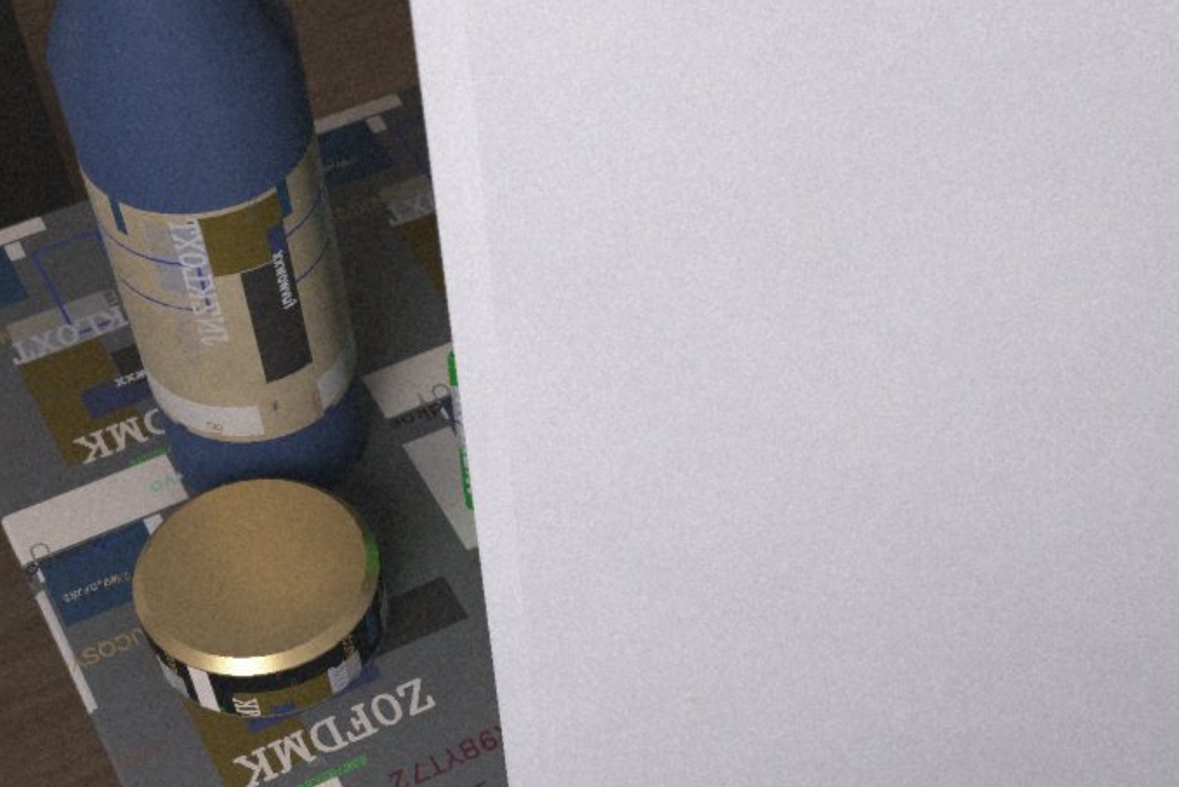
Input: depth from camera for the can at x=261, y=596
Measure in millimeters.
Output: approximately 669 mm
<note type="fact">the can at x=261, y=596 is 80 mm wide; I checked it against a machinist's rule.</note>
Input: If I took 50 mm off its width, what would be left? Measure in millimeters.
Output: 30 mm
